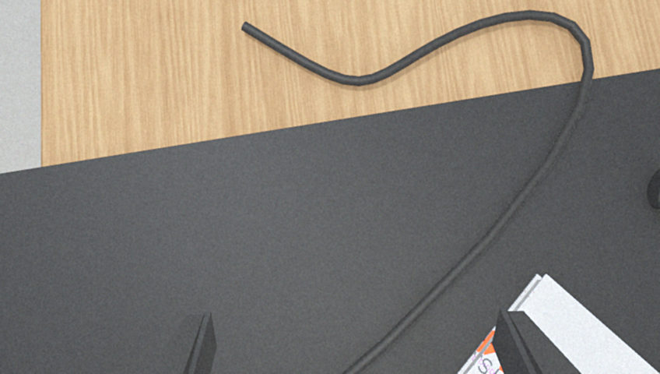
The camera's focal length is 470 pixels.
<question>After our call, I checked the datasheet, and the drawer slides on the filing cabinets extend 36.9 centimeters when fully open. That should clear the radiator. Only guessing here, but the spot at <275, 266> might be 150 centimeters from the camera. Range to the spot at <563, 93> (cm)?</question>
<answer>24.2</answer>
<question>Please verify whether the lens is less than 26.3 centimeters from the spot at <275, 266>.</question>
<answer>Yep.</answer>
